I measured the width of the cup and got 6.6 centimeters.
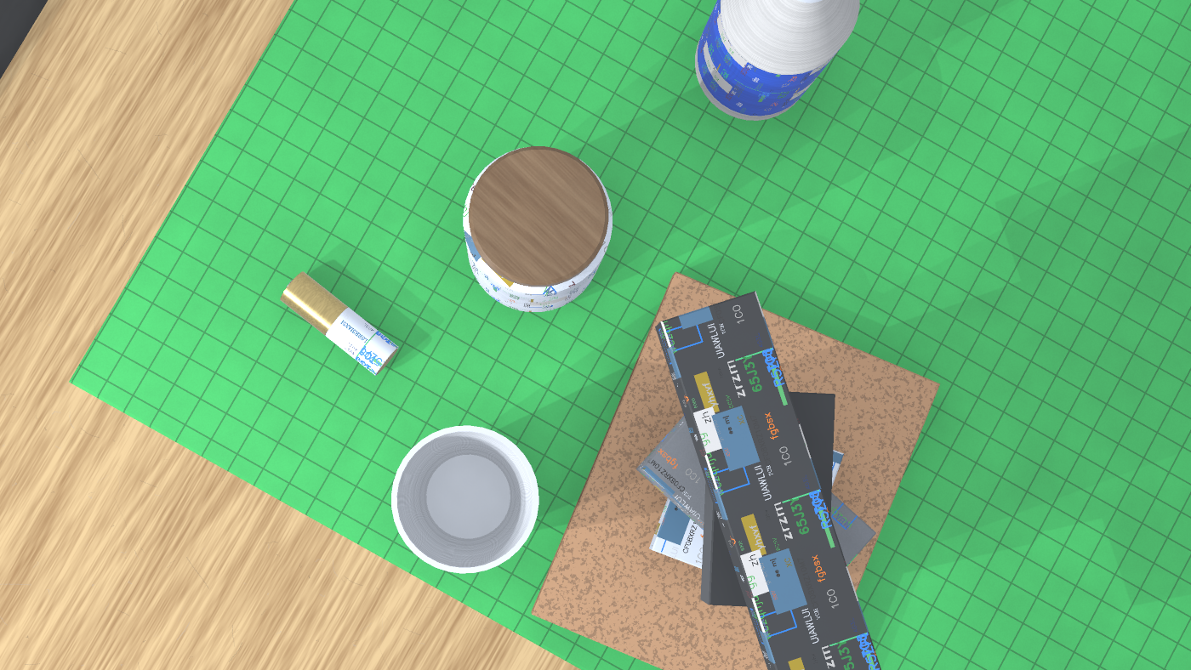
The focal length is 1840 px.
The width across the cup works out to 6.6 centimeters.
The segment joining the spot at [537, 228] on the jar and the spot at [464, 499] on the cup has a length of 16.8 centimeters.
